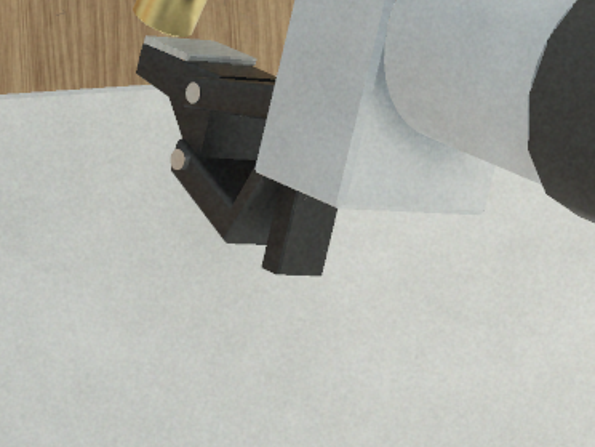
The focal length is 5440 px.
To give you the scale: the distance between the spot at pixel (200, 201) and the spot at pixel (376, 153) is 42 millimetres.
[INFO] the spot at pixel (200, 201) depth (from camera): 862 millimetres
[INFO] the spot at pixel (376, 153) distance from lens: 832 millimetres
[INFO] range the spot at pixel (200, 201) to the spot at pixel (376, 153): 42 millimetres
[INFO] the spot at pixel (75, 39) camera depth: 1579 millimetres
